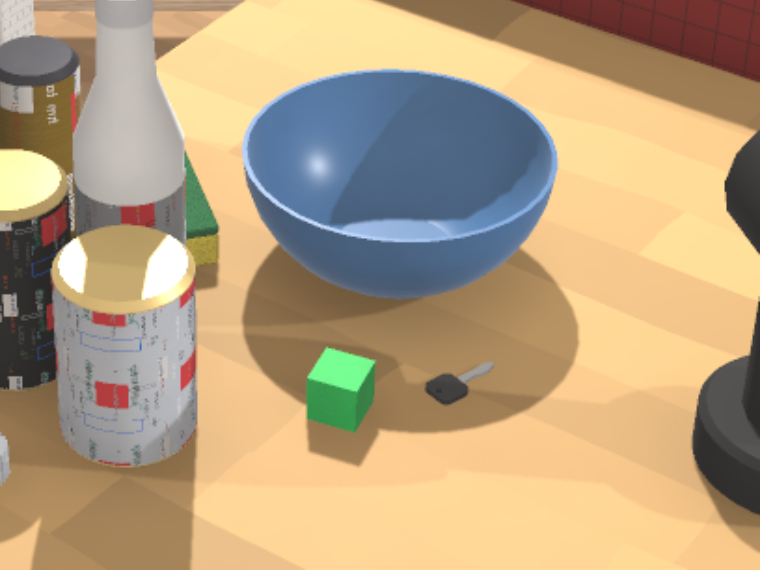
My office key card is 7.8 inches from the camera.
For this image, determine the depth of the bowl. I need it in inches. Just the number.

51.2

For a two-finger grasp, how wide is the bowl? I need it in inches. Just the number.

7.1

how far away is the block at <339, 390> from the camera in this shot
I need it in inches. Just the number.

43.9

